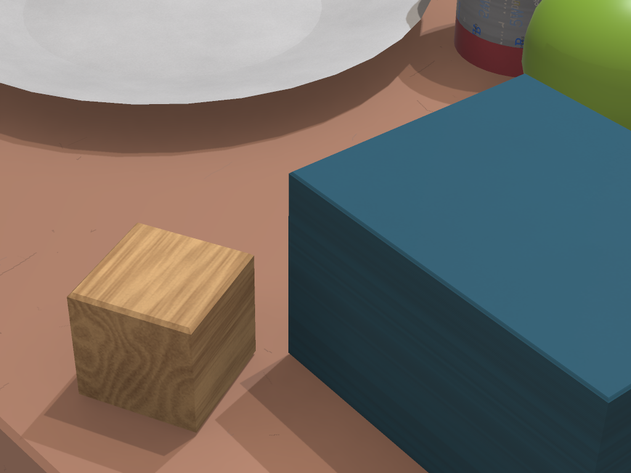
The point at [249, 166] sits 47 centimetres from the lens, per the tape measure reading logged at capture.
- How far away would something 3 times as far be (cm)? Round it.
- 141 centimetres
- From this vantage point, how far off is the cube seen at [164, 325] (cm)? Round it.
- around 34 centimetres
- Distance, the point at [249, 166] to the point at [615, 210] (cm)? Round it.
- around 17 centimetres
